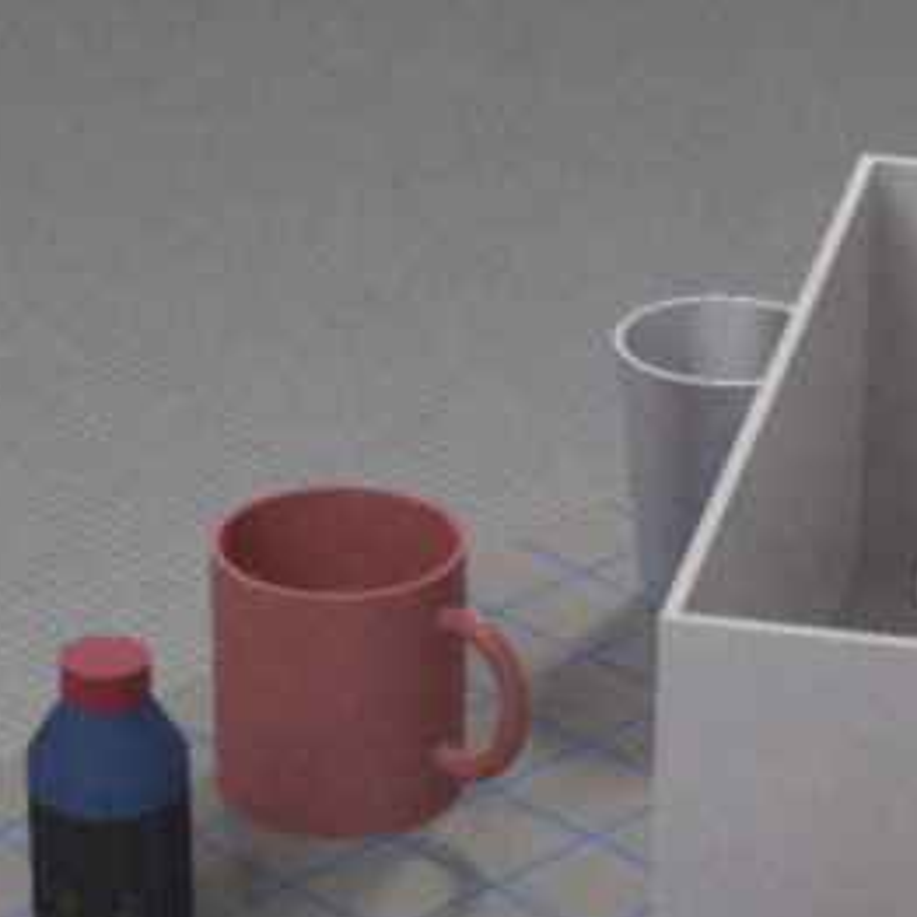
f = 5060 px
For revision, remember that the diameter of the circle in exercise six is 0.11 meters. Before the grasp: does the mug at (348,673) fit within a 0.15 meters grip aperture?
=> yes
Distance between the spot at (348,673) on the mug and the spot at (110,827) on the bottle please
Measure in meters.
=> 0.13 meters
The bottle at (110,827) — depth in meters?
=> Depth: 1.66 meters.
